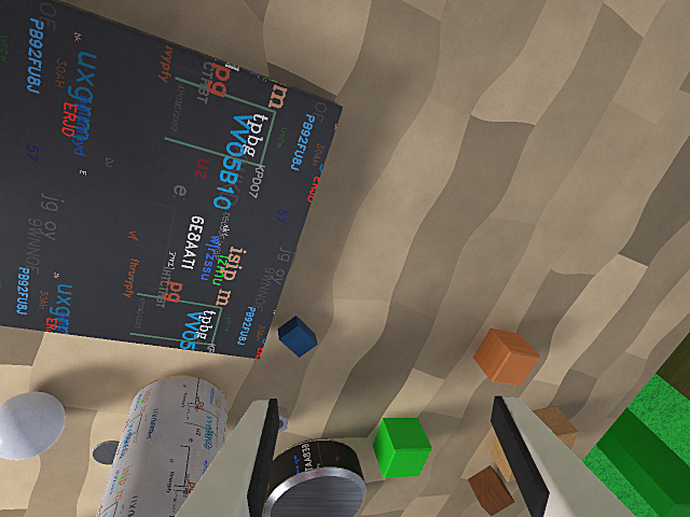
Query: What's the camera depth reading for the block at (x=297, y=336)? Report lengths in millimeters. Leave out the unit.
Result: 280
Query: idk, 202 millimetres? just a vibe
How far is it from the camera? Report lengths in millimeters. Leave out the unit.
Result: 280
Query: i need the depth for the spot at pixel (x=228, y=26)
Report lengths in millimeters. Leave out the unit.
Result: 200
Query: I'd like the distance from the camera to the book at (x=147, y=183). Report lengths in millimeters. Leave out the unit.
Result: 203
